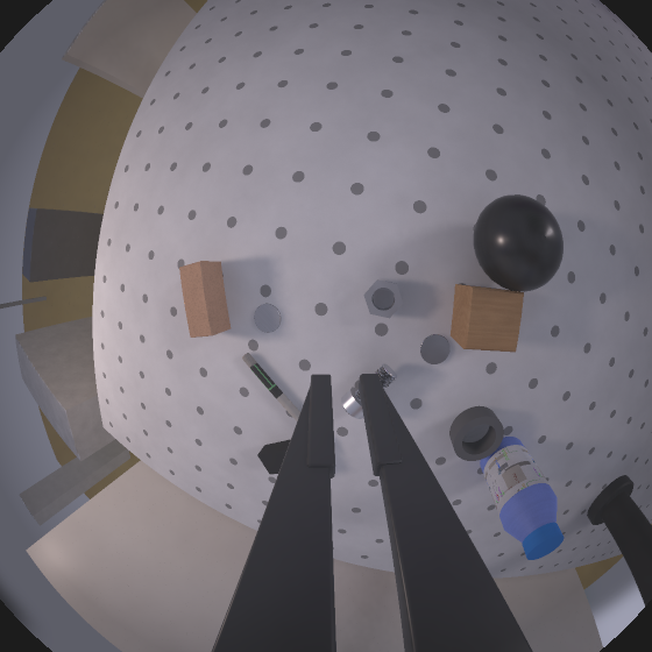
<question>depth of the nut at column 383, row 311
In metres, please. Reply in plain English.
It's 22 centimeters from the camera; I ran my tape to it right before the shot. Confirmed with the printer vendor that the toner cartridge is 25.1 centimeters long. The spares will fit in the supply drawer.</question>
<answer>The camera is 0.22 m from the nut at column 383, row 311.</answer>
